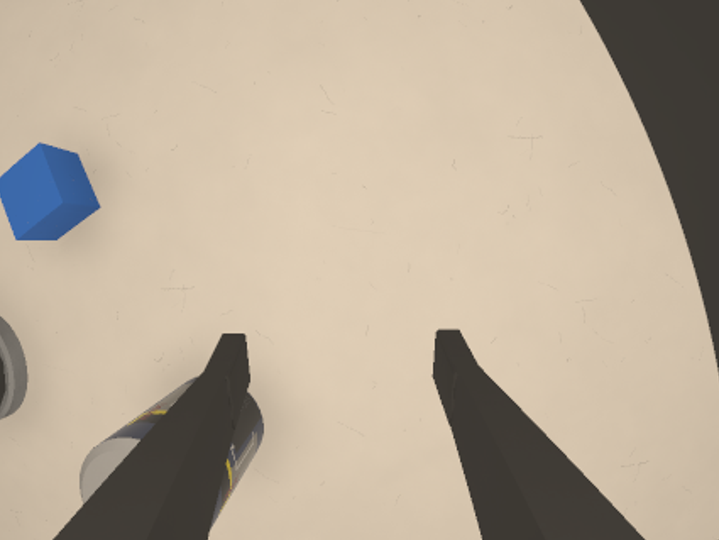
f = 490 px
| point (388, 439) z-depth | 30.1 centimeters |
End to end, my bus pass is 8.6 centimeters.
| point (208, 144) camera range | 29.6 centimeters |
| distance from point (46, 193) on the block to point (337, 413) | 23 centimeters |
